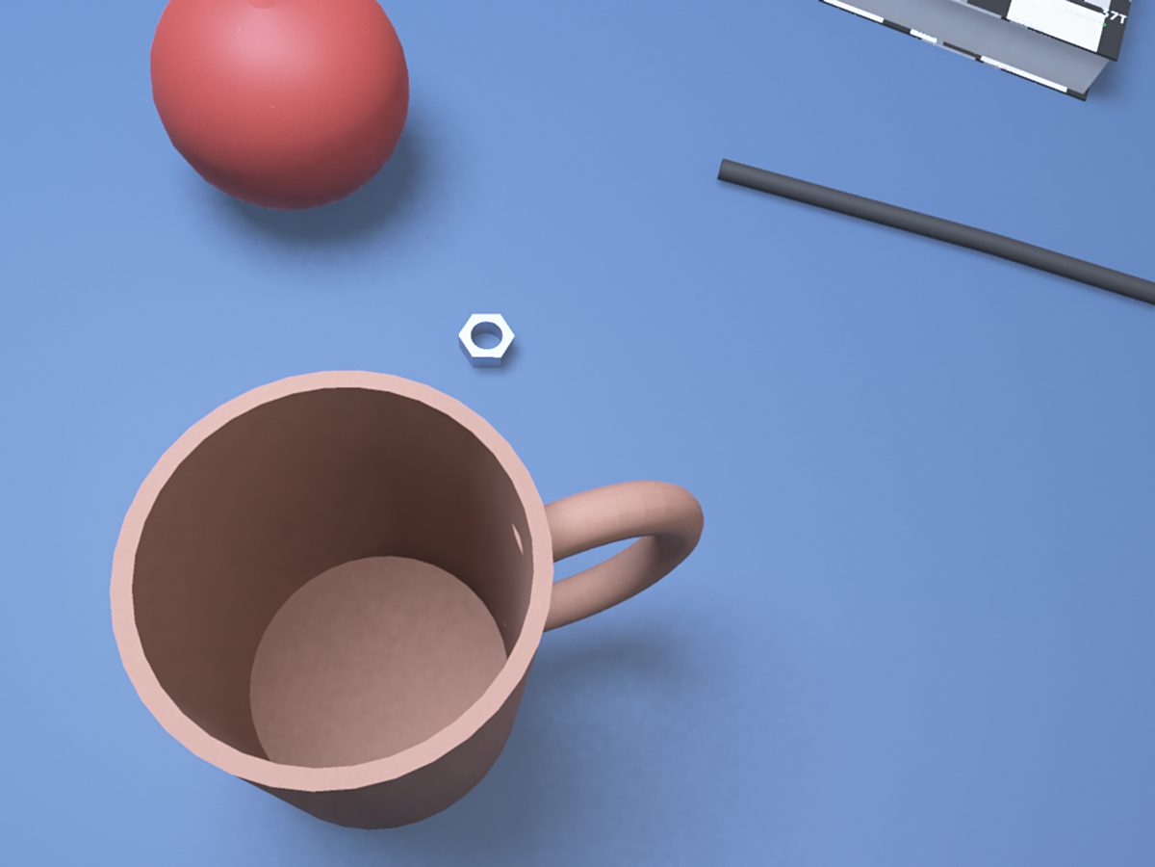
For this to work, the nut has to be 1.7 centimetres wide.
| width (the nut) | 1.4 centimetres |
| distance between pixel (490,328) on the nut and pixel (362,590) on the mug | 7.9 centimetres |
